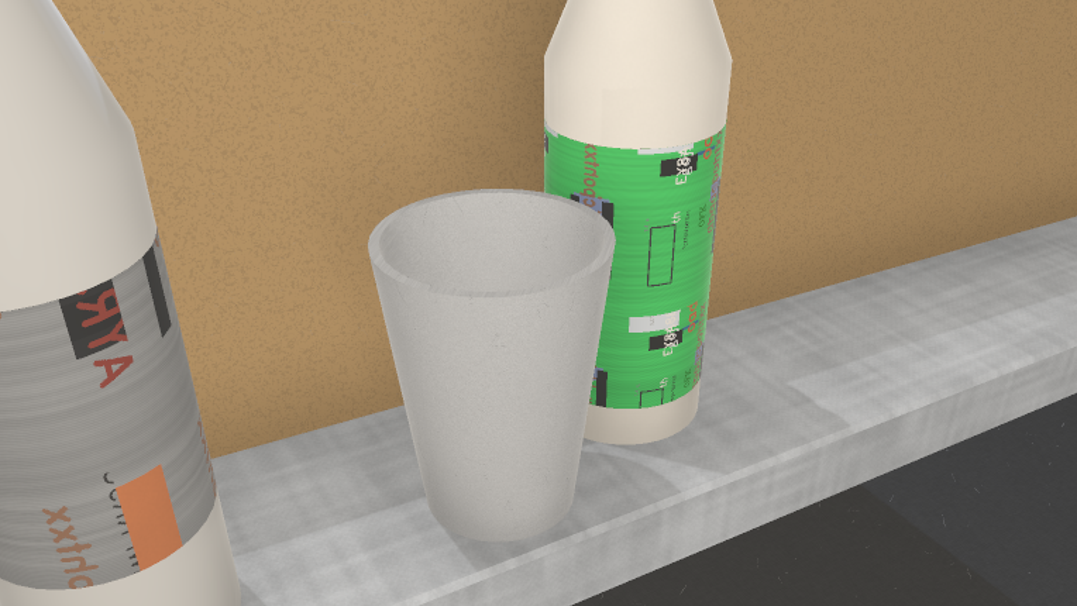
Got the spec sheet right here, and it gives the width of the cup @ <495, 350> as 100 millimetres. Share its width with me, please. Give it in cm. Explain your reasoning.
Physical span: about 10.0 cm (as stated)
Answer: 10.0 cm
